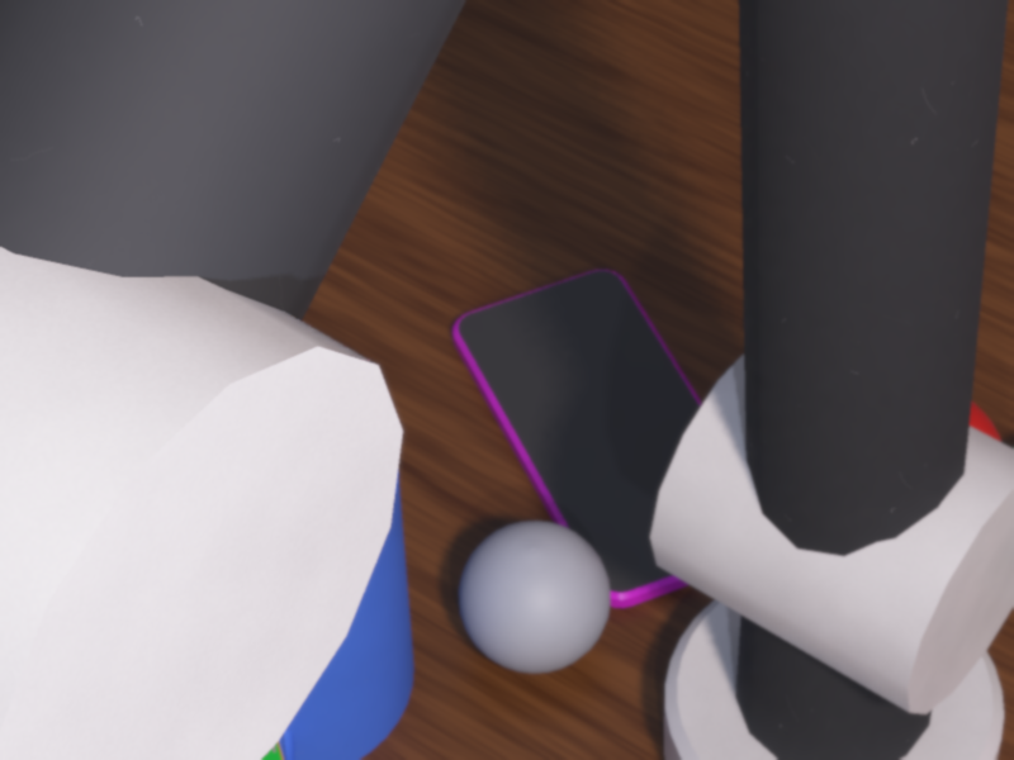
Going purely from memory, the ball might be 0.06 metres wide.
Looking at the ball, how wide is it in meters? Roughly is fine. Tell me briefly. The ball has a width of 0.05 metres.
